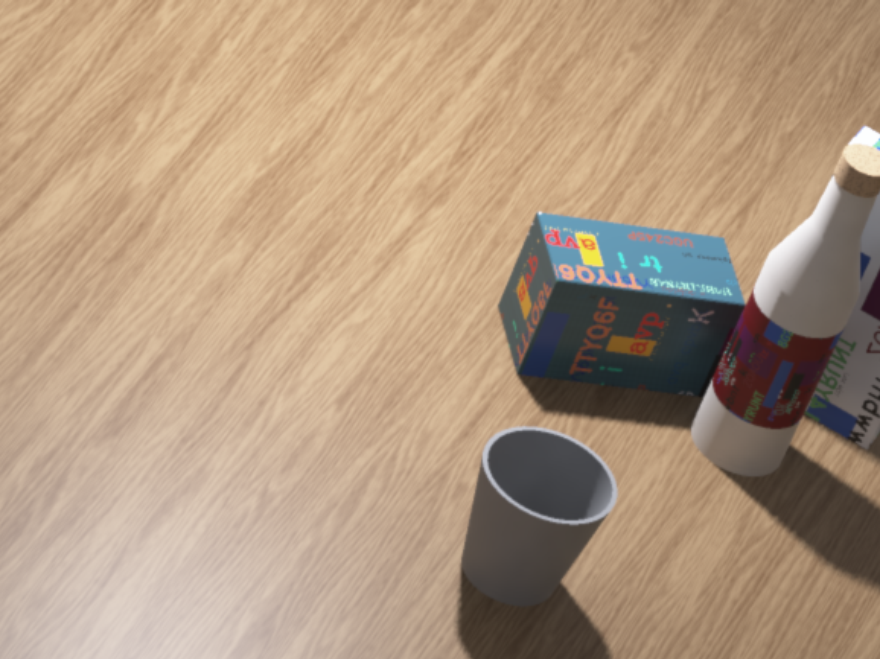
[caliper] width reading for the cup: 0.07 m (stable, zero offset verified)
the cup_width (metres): 0.07
